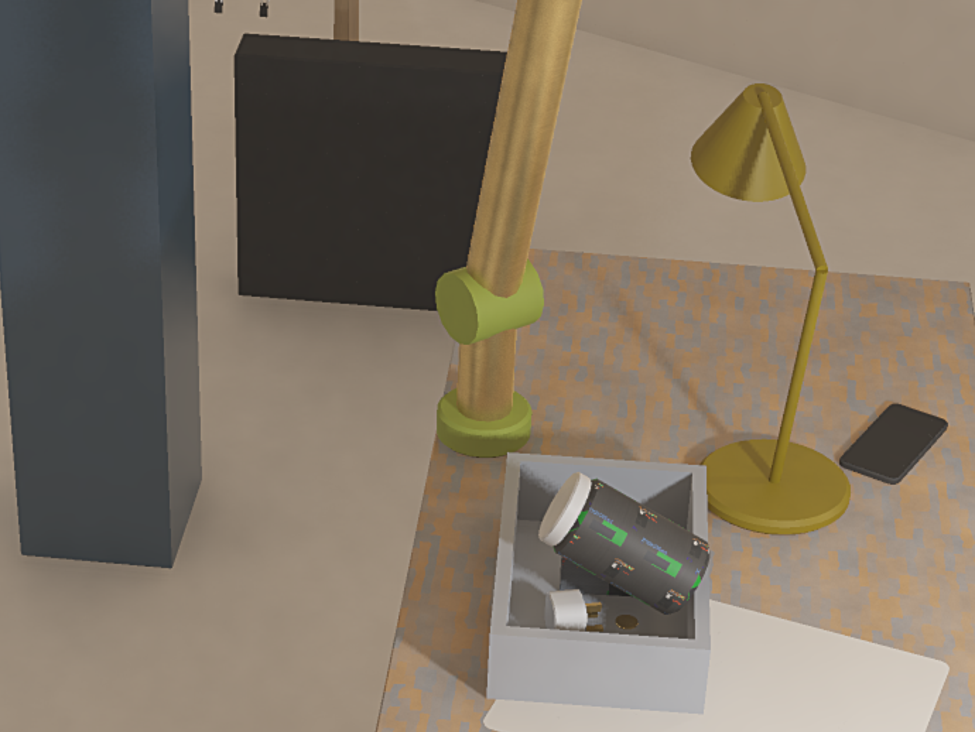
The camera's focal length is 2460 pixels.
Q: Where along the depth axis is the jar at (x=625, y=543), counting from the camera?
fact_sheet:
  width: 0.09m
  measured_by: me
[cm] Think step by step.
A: Actual size ≈ 9.0 cm (given)
Edges: (604, 580), (645, 508)
Apparent size = √((645 - 604)² + (580 - 508)²) = 83 px
Distance from the camera = focal length × actual size / apparent size = 2460 × 9.0 / 83 = 266.7 cm
